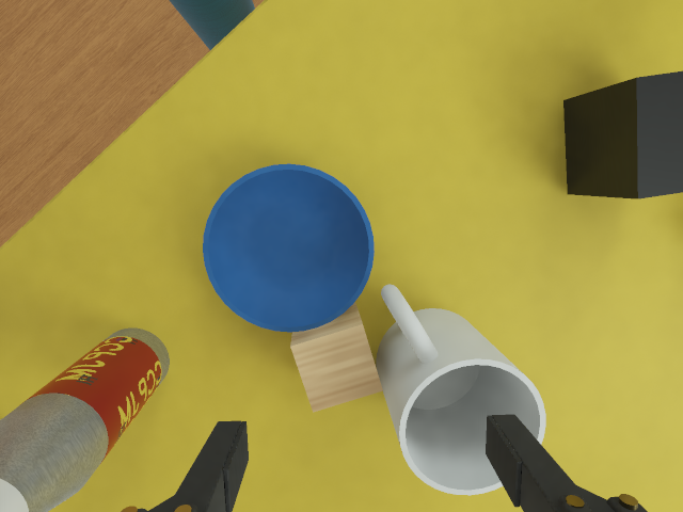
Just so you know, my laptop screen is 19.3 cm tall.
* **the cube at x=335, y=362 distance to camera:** 24.1 cm
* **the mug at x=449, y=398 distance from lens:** 29.1 cm
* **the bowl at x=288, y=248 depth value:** 26.5 cm
